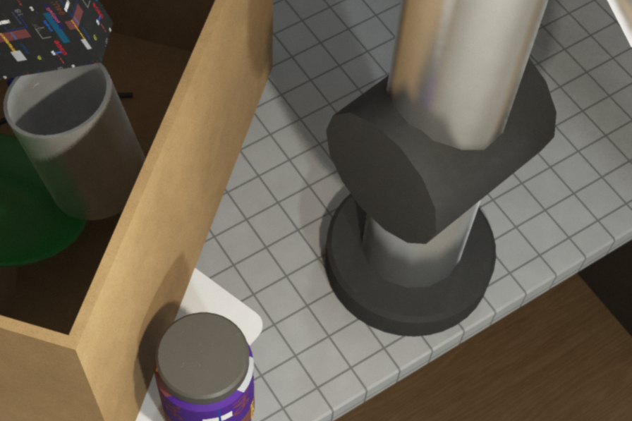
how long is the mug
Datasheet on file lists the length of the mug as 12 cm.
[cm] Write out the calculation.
Actual size = 12.0 cm (as stated)
No estimate is needed, so the answer is 12.0 cm.
